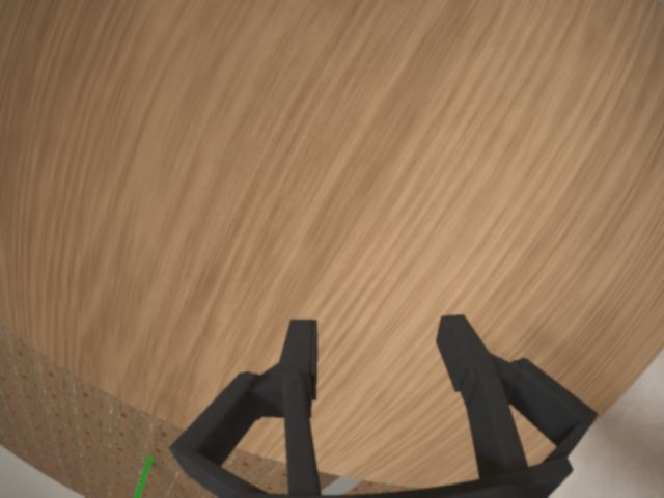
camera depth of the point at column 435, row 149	8 inches
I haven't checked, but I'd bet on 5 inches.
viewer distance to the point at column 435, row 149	8 inches
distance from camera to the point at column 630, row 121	8 inches
